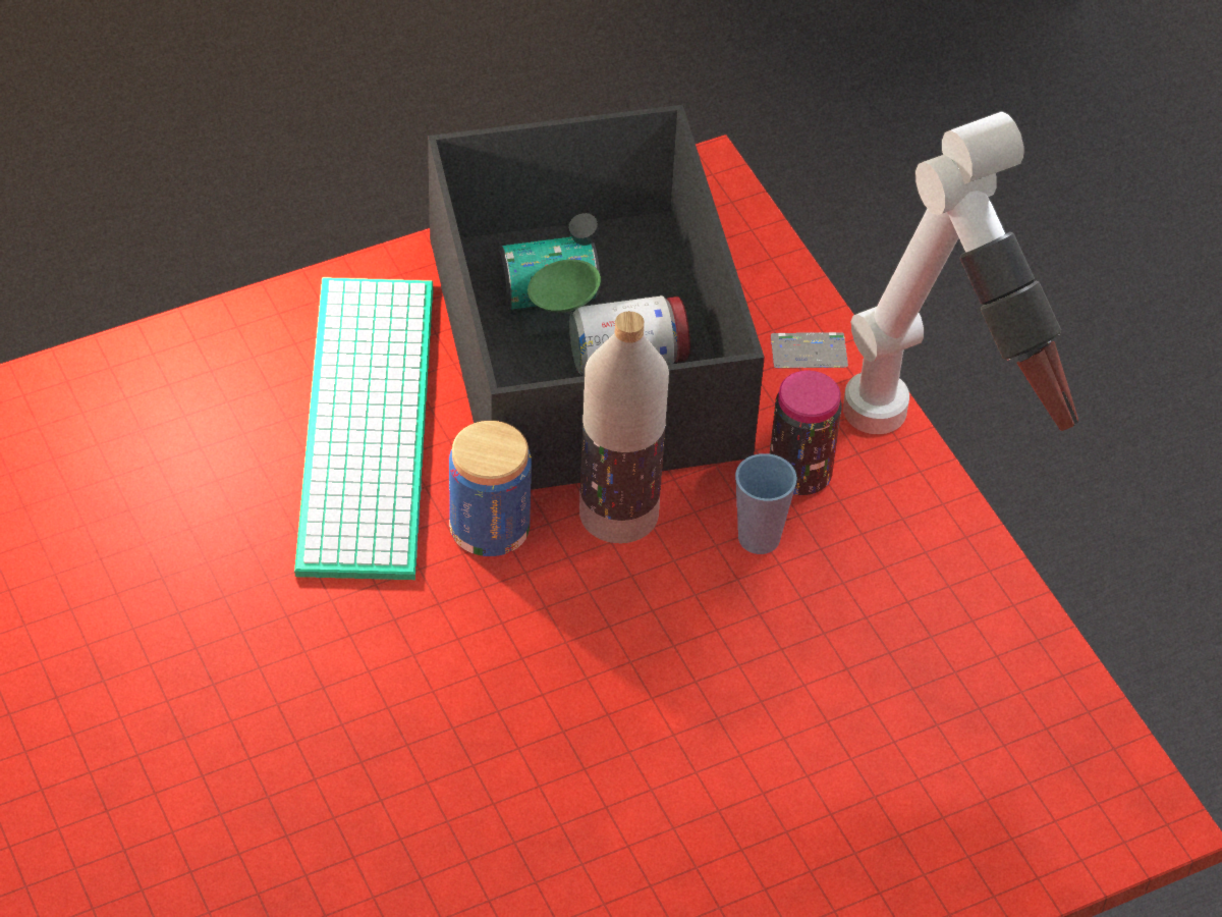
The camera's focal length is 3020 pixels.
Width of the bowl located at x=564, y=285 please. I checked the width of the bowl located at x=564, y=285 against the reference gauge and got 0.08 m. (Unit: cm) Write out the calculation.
Physical span ≈ 8.0 cm (given)
There's nothing to calculate: the width is 8.0 cm.
